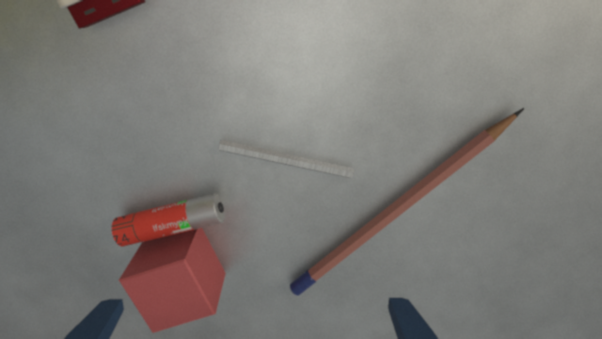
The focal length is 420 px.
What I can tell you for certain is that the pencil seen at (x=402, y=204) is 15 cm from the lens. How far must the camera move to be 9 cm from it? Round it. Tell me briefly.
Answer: That comes to 6 cm.
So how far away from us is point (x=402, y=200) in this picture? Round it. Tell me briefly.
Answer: The depth is 15 cm.
